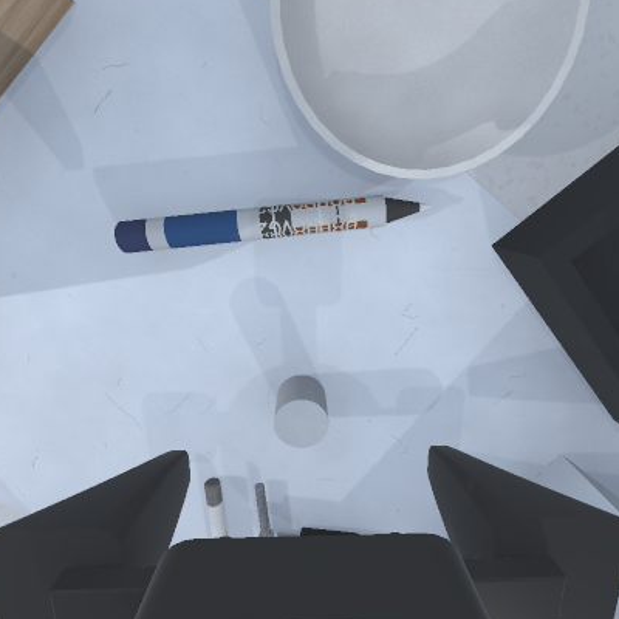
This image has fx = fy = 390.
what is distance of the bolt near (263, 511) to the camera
19.4 cm
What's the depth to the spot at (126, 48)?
14.3 cm
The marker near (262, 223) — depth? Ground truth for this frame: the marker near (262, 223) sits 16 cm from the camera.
16 cm
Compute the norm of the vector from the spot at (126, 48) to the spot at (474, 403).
21.9 cm
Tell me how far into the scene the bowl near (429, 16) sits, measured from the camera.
14.9 cm
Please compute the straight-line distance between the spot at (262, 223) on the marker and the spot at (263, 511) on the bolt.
15 cm
